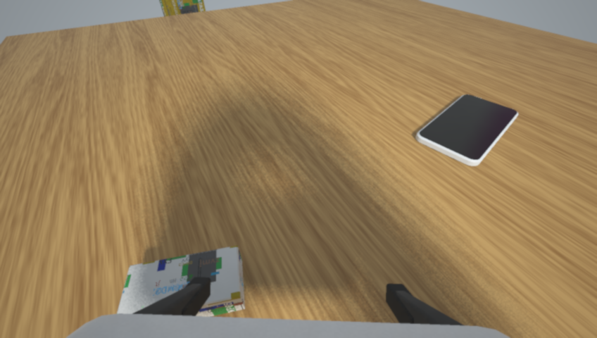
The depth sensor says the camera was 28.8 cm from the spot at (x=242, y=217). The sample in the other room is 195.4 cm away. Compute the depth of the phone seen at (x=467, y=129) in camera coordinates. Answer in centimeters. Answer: ~39.1 cm.
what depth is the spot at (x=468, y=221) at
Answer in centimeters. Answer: ~28.4 cm.
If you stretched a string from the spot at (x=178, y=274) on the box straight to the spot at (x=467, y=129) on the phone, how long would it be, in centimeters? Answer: ~42 cm.
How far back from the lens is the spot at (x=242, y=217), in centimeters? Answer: 28.8 cm.
